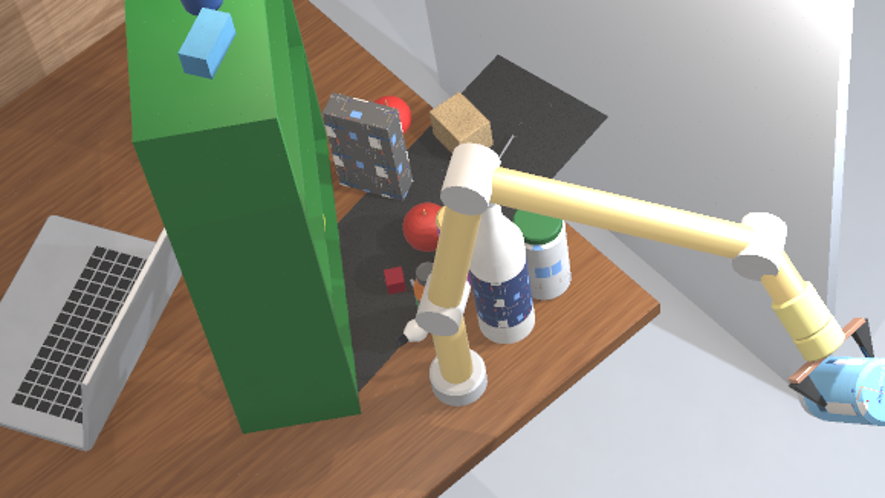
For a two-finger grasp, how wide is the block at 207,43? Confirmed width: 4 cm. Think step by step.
Actual size = 4.0 cm, as given
No estimate is needed, so the answer is 4.0 cm.
